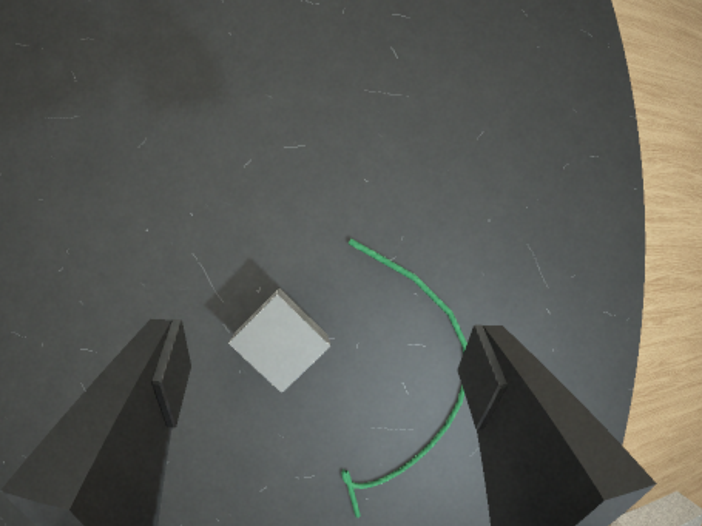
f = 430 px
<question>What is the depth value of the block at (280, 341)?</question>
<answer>around 0.22 m</answer>
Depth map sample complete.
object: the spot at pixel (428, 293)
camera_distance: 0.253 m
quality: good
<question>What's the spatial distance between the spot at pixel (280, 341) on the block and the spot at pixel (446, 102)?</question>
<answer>around 0.174 m</answer>
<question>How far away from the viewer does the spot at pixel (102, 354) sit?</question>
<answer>around 0.234 m</answer>
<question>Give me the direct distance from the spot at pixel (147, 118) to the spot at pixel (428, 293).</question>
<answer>around 0.2 m</answer>
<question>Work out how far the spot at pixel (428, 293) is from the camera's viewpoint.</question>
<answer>0.253 m</answer>
